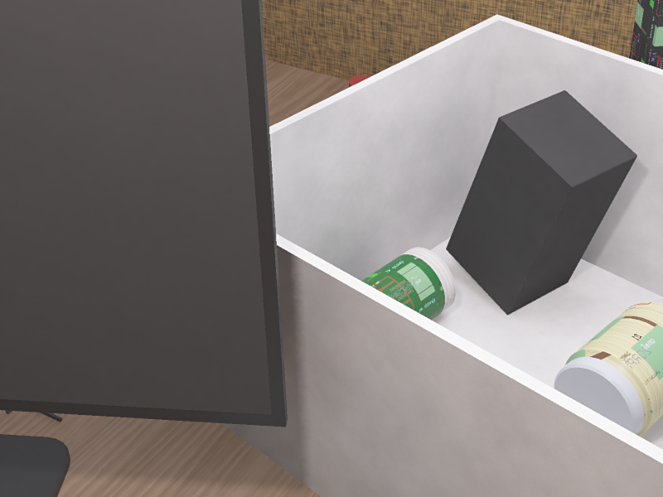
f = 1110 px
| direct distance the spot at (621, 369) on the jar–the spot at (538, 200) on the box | 16.4 cm |
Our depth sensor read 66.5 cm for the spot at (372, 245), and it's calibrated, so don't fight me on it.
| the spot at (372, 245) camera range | 66.5 cm |
